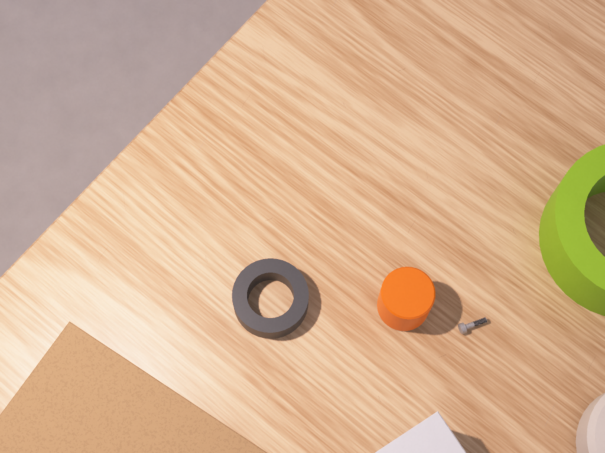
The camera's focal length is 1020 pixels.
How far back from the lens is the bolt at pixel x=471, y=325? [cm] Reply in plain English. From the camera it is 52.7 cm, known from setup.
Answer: Using the given value, 52.7 cm.
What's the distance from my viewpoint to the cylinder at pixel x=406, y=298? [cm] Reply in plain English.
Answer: 50.7 cm.
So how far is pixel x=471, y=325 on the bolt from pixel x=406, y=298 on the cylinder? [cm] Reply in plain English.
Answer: Straight line: 4.3 cm.
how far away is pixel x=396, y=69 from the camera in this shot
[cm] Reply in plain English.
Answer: The camera is 57.9 cm from pixel x=396, y=69.
